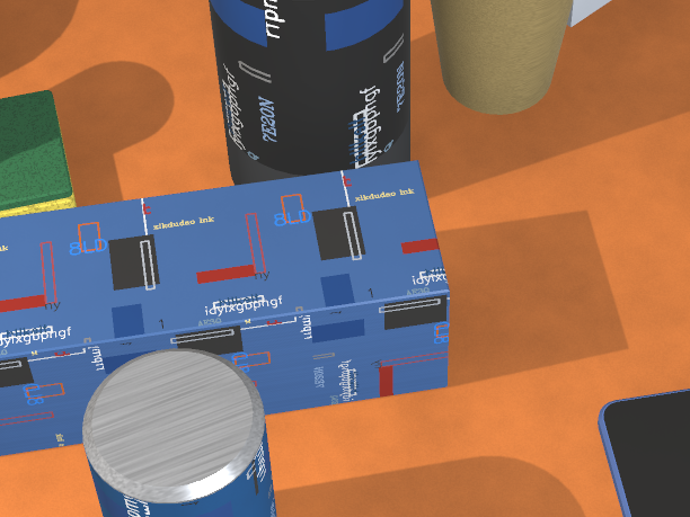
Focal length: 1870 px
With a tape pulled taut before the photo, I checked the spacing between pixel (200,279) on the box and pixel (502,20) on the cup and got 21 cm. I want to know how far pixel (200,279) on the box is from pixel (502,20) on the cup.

21 cm.

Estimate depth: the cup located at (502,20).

92.2 cm.

